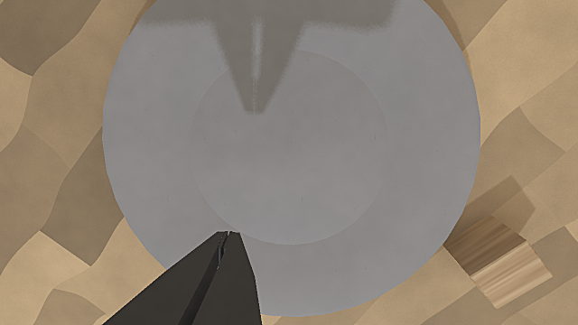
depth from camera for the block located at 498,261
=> I'd say 7.5 in.
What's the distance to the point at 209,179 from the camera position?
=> I'd say 8.7 in.
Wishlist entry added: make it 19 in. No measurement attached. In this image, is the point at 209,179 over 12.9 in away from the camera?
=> no
